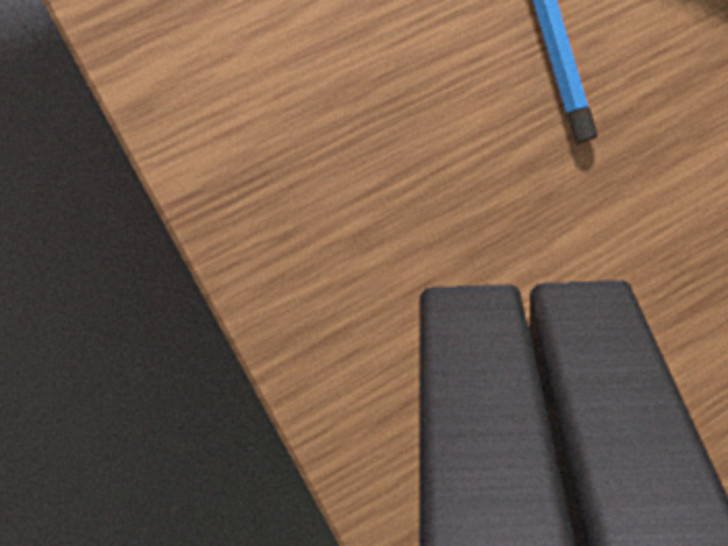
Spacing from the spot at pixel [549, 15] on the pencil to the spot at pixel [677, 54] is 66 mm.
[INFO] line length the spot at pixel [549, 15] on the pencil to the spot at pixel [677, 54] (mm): 66
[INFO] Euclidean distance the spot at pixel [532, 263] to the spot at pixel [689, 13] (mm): 137
